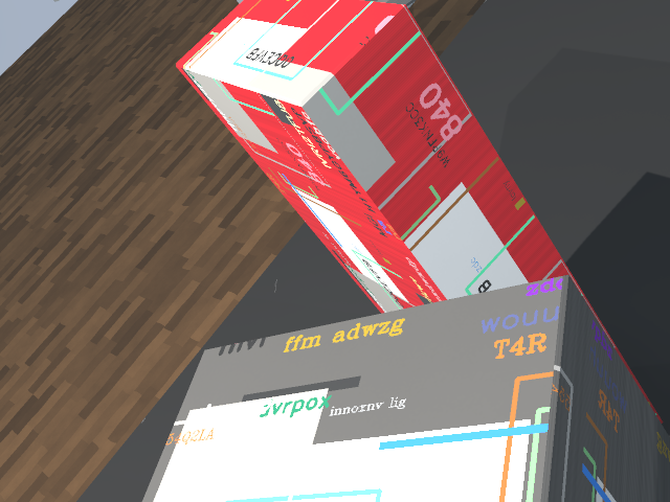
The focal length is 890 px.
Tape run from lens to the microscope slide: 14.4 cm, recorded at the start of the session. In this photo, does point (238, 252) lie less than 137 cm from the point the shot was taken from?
no

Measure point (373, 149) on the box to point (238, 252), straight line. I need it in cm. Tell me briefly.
Straight line: 164.6 cm.

